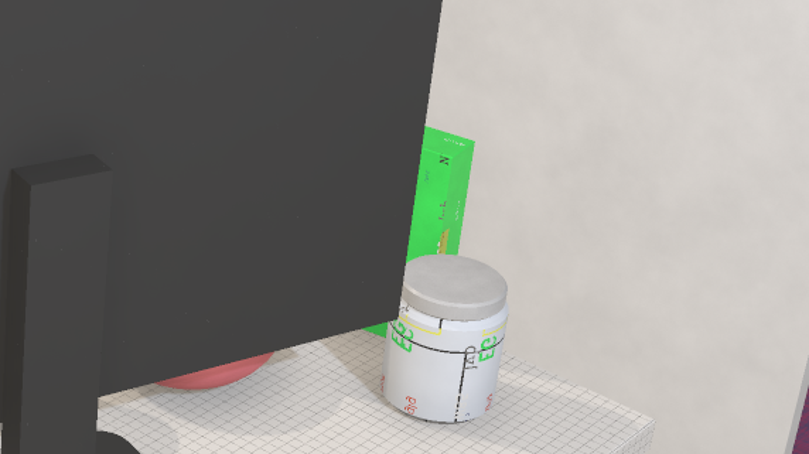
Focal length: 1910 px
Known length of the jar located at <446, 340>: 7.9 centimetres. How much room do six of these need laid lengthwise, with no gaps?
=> 47.4 centimetres.
